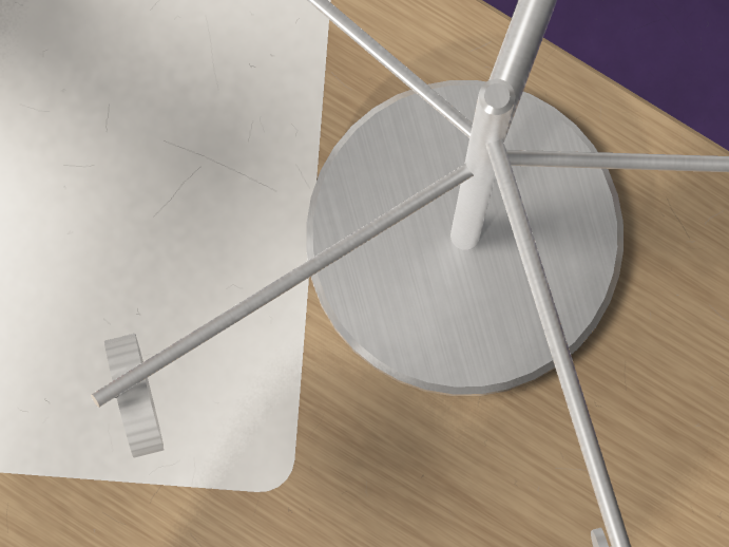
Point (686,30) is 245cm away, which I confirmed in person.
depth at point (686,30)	245cm.
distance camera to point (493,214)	159cm.
